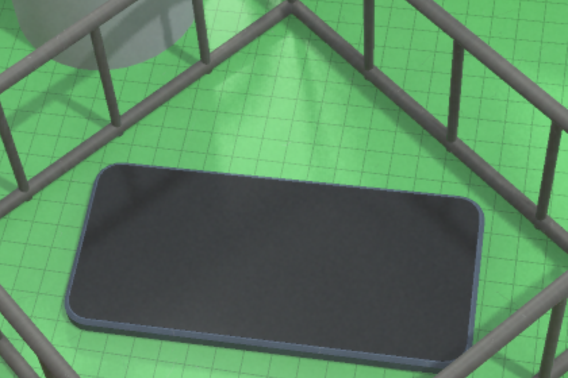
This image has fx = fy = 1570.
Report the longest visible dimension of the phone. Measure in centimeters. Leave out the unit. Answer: 15.1
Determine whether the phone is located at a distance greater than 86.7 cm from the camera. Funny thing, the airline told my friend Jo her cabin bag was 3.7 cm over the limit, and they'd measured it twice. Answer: no
